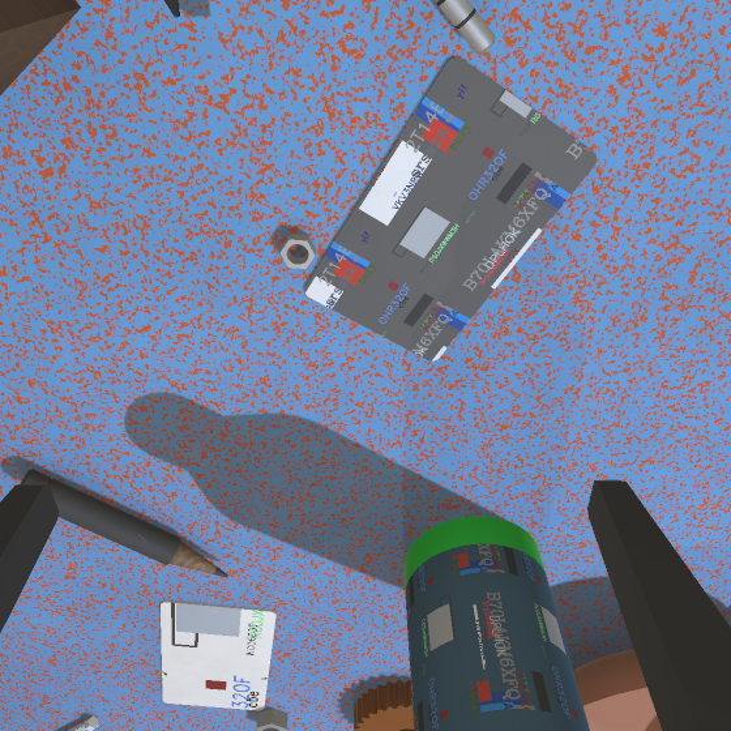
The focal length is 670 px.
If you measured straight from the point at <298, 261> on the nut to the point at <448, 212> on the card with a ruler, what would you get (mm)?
Approx. 50 millimetres
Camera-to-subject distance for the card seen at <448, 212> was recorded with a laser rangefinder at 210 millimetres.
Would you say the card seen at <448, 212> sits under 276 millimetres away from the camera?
Yes
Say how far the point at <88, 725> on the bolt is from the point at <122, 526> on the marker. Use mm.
Approx. 168 millimetres
